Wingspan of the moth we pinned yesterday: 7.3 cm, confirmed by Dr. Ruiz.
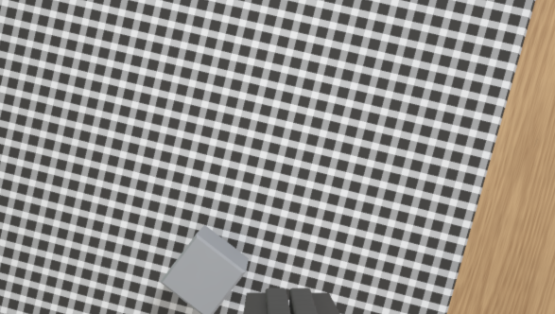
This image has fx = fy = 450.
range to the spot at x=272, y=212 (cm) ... 22.9
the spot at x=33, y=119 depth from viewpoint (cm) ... 22.6
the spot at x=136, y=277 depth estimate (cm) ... 22.7
